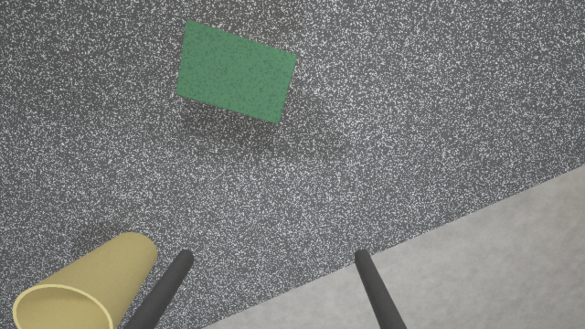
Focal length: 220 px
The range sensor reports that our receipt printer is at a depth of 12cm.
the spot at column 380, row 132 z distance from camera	26.1cm.
